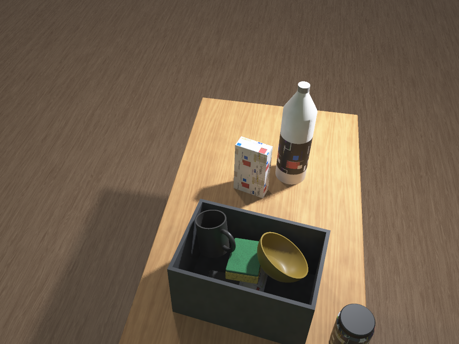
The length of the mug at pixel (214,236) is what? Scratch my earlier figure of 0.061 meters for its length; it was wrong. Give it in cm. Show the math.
Distance from the camera: about 105.9 cm
Edges: (204, 210), (220, 255)
Apparent size = sqrt((220 - 204)^2 + (255 - 210)^2) = 48 px
Focal length: about 480 px
True size = distance from the camera * apparent size / focal length = 105.9 * 48 / 480 = 10.6 cm
